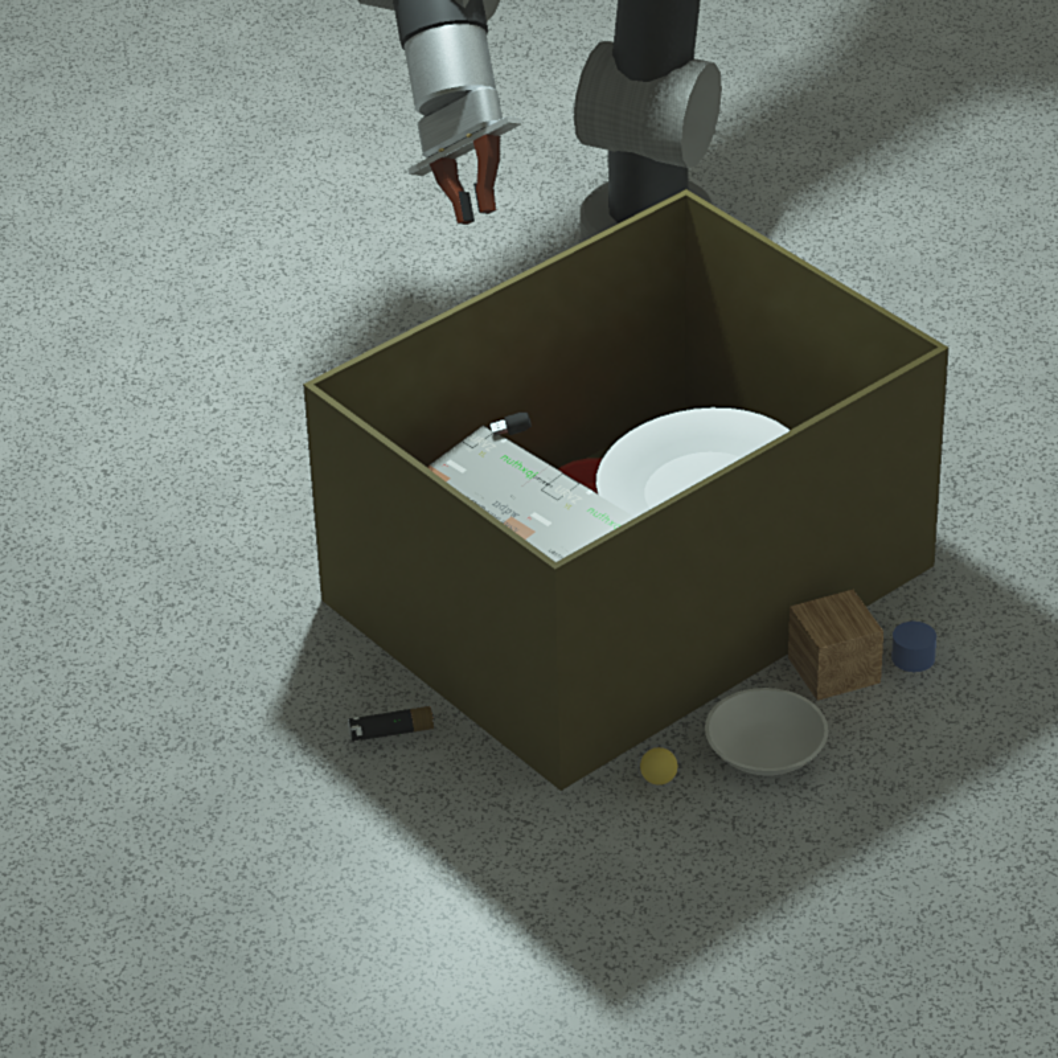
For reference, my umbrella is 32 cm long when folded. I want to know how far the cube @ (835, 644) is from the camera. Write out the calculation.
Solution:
True span ≈ 8.0 cm
Opposite edges: (788, 657), (883, 631)
Apparent span = sqrt((883 - 788)^2 + (657 - 631)^2) = 98 px
Focal length ≈ 3360 px
Distance from the camera = focal length * true span / apparent span = 3360 * 8.0 / 98 = 274.3 cm
